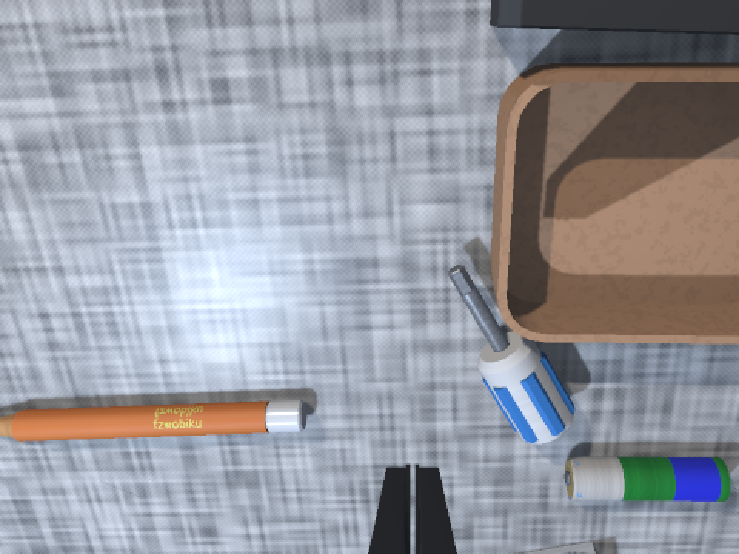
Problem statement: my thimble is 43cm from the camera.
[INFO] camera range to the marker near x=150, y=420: 26.9cm
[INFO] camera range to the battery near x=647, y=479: 25.4cm
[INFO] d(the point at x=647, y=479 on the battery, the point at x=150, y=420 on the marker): 21cm
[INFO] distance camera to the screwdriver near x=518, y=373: 22.9cm
